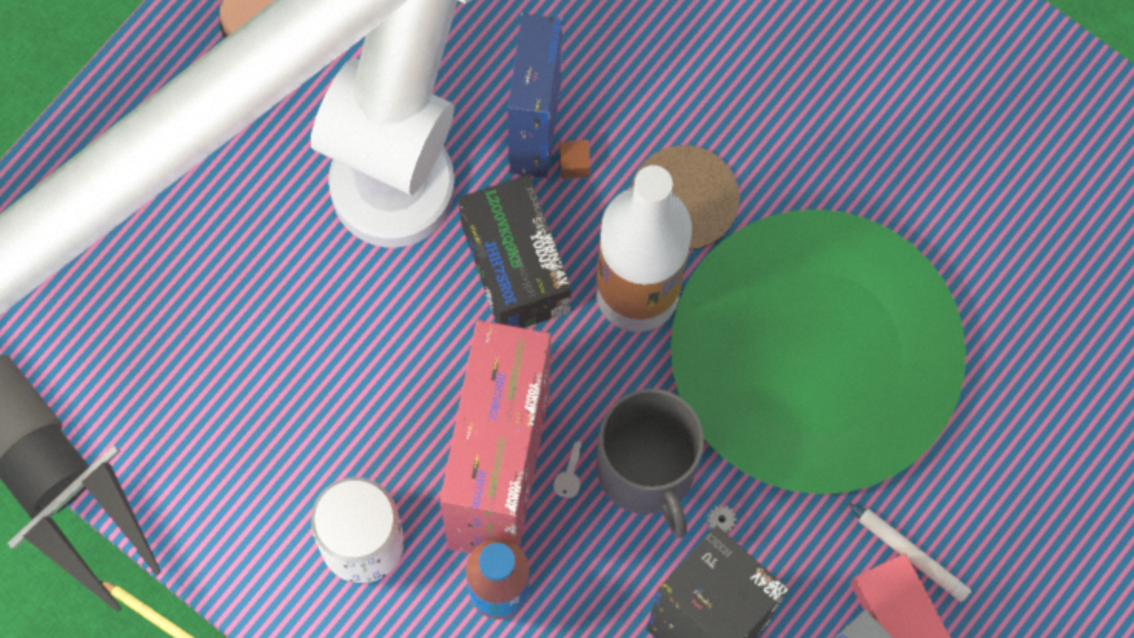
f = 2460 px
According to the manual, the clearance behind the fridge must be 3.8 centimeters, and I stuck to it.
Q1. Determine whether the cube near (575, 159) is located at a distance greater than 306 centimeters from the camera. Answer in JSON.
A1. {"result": false}

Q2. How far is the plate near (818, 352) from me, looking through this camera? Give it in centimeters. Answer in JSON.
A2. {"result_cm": 224}

